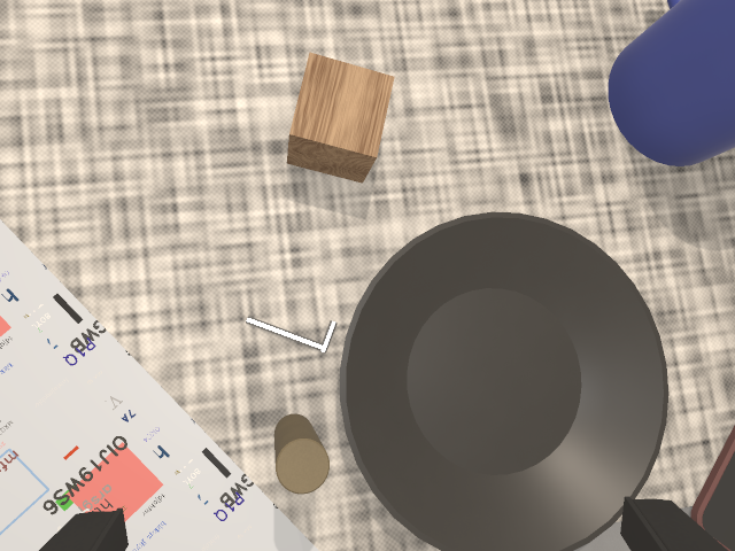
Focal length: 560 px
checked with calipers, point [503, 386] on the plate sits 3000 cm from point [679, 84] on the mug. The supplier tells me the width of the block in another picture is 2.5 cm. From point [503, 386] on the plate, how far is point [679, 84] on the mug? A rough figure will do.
I think there's been a mix-up: it looks like 18 cm, not 3000 cm.
